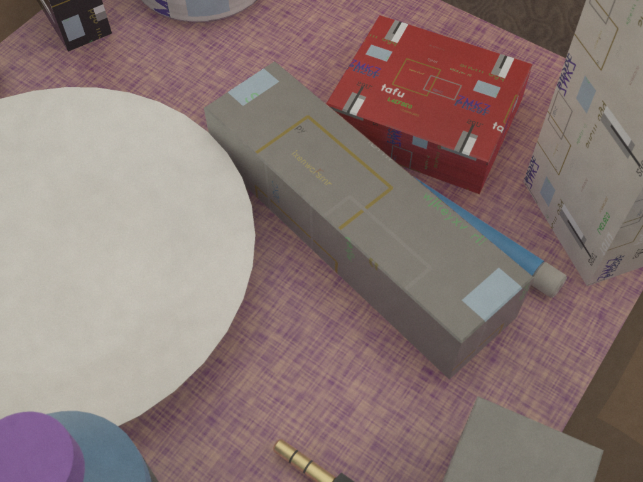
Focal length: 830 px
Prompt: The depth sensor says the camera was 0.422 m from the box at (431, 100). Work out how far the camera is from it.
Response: 0.422 m

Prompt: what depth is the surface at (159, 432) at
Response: 0.362 m

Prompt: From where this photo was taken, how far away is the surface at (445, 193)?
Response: 0.427 m

